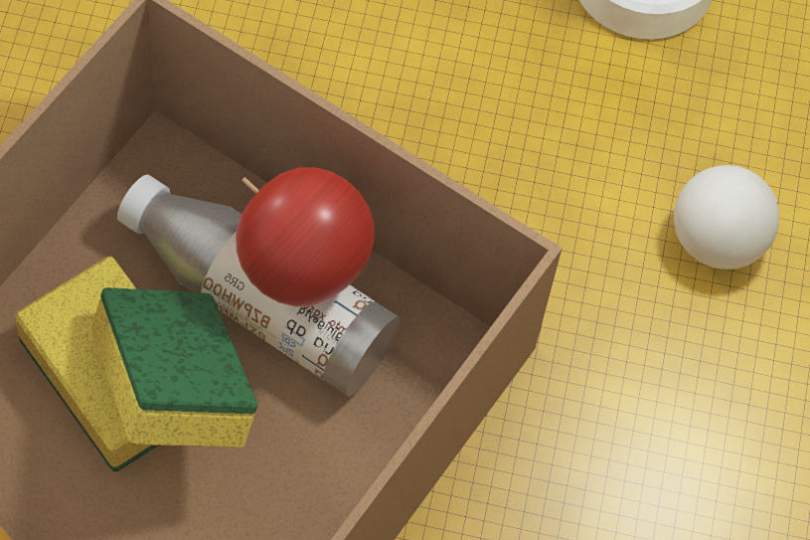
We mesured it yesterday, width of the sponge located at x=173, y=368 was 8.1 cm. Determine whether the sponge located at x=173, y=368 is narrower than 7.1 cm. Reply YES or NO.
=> NO.
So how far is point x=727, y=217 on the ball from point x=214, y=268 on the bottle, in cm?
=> Approximately 33.2 cm.
